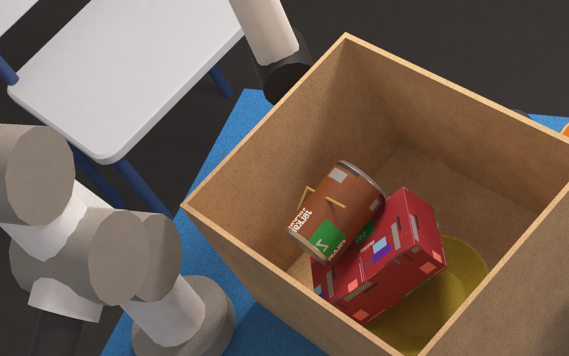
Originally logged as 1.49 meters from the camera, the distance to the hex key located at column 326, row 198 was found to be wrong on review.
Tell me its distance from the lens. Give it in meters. The camera sees the hex key located at column 326, row 198 at a depth of 1.5 meters.
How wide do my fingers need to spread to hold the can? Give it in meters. The can has a width of 0.07 meters.
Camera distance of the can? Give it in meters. The z-distance from the camera to the can is 1.49 meters.
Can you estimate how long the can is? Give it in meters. The true length of the can, not its pixel size, is 0.12 meters.
